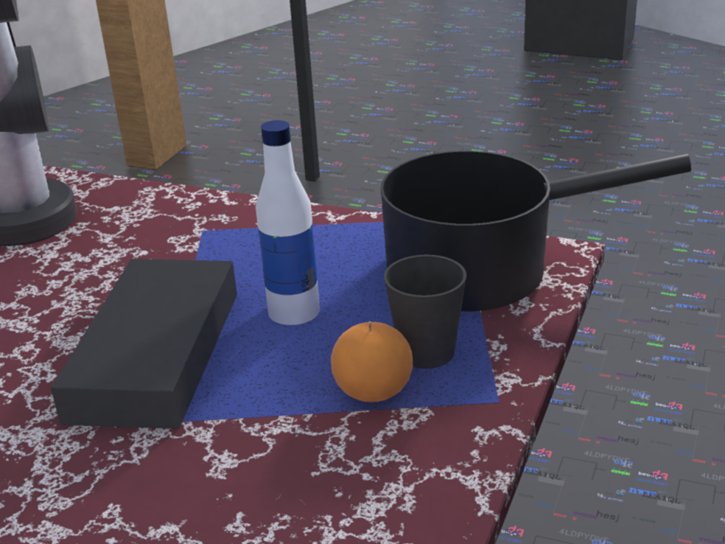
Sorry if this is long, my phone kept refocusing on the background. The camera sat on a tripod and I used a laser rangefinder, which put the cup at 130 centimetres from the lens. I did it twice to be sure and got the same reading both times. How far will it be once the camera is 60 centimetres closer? 70 centimetres
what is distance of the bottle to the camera 137.2 centimetres
